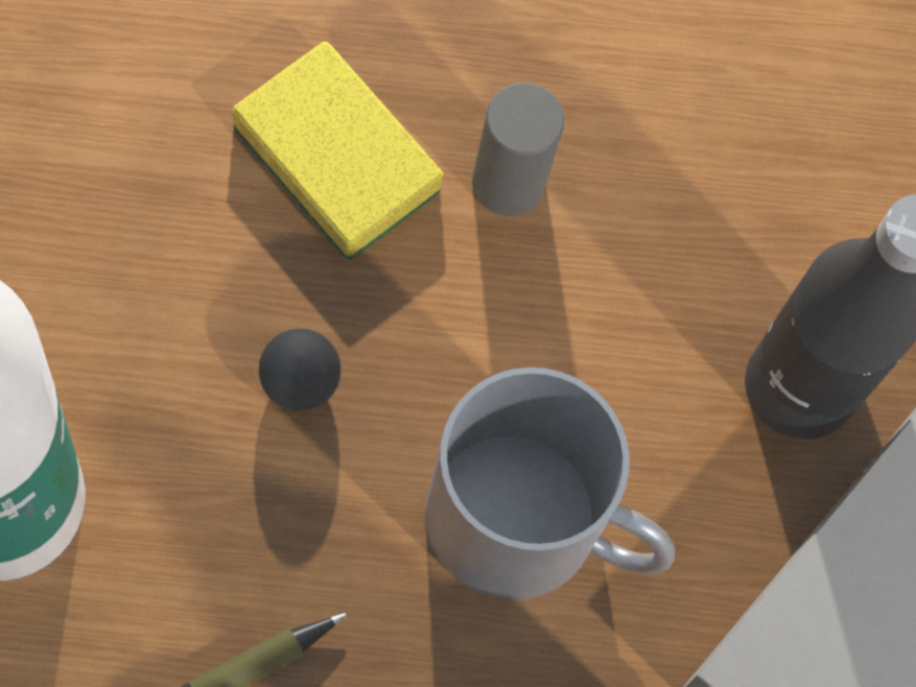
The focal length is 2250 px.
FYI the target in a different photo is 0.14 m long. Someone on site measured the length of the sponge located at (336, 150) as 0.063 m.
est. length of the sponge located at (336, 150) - 0.063 m
